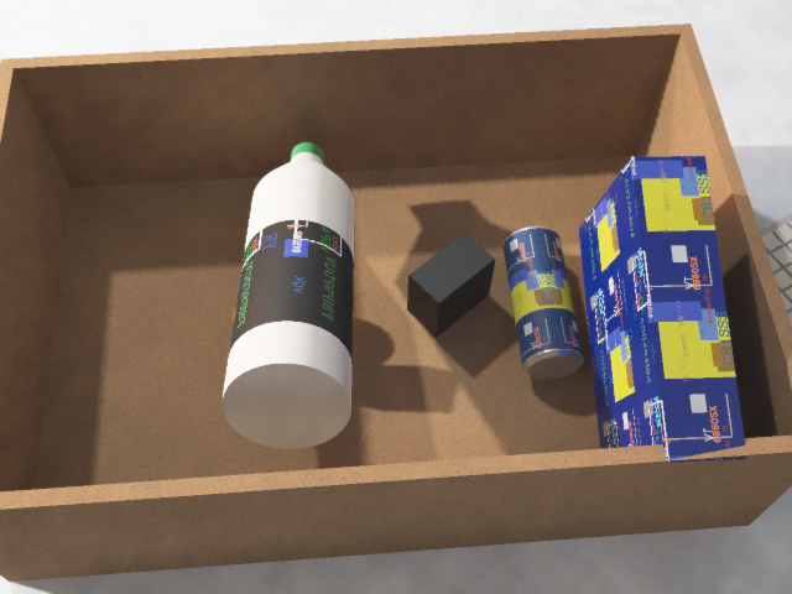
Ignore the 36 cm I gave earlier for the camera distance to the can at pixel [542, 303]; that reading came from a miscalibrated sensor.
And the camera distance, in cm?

82.2 cm

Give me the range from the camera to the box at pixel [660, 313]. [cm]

65.6 cm

